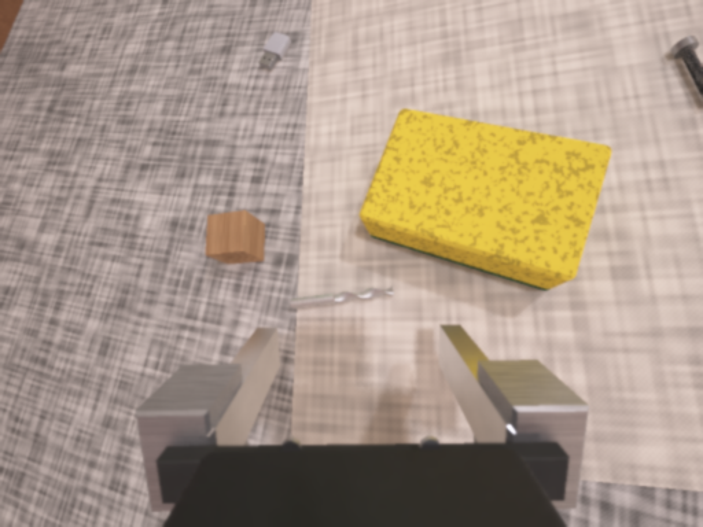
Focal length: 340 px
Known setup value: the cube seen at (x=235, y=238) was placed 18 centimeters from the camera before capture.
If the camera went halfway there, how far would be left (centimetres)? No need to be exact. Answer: 9 centimeters.
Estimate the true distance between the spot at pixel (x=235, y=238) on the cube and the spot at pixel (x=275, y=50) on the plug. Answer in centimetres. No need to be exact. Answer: ~14 centimeters.
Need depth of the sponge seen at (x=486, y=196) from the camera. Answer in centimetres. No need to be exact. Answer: ~14 centimeters.
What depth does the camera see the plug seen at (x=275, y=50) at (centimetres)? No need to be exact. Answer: ~23 centimeters.
